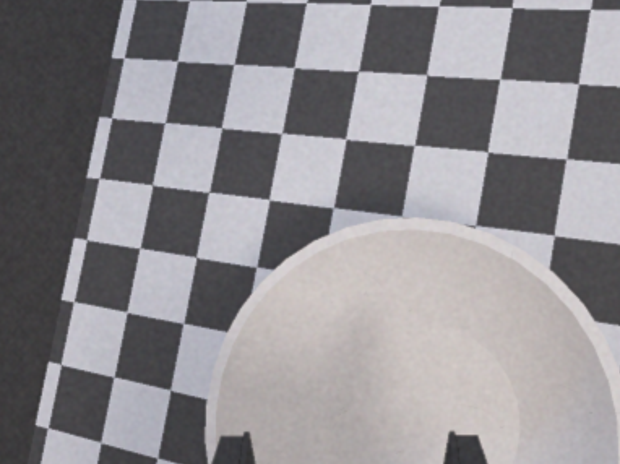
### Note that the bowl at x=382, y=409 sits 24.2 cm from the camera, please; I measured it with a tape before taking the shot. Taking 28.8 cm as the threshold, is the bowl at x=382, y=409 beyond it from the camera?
no

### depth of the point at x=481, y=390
23.1 cm

